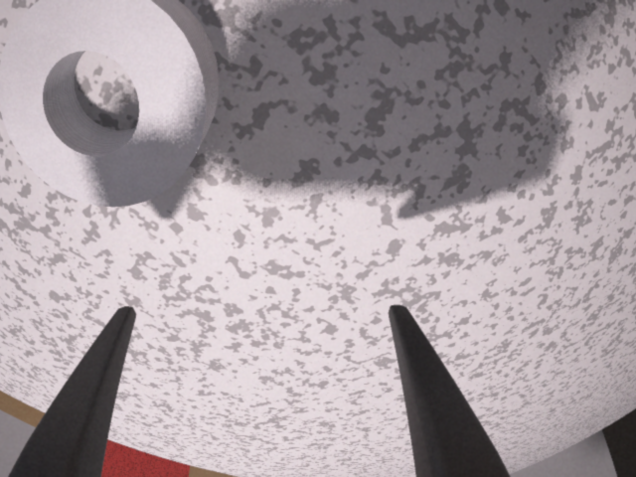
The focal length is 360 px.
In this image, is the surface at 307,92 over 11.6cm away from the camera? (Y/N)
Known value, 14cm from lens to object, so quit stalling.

Y

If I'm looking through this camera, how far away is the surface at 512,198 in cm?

18cm

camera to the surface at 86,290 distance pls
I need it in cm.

20.9cm

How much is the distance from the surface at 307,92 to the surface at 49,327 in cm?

27.9cm

